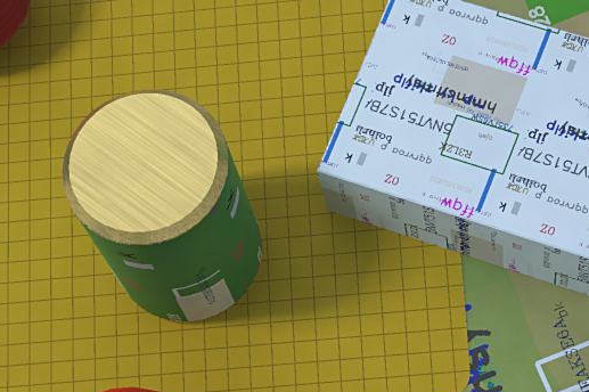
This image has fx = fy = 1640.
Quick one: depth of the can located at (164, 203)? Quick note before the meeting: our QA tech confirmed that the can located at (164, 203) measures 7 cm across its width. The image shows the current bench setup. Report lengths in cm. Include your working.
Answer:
Real size = 7.0 cm (as stated)
Edge pixels: (93, 241), (236, 170)
Size in pixels = sqrt((236 - 93)^2 + (241 - 170)^2) = 160 px
Depth = focal length * real size / size in pixels = 1640 * 7.0 / 160 = 71.8 cm
